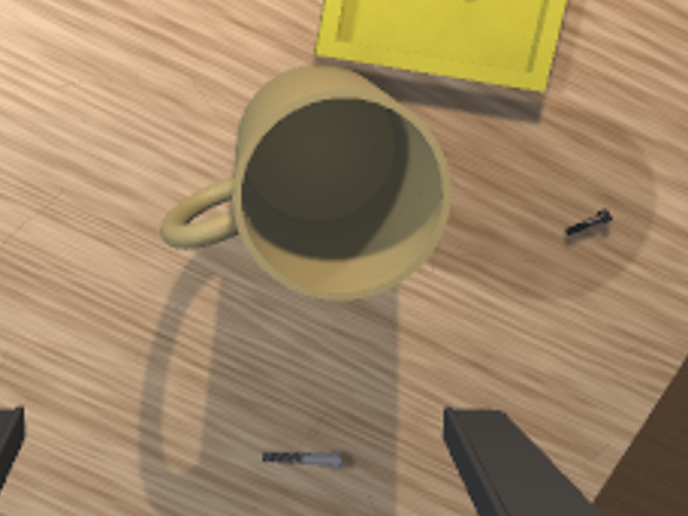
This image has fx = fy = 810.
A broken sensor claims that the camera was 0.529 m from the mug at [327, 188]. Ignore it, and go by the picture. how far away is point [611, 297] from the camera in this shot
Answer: roughly 0.441 m
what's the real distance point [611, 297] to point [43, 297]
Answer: roughly 0.291 m
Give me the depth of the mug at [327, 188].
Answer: roughly 0.4 m
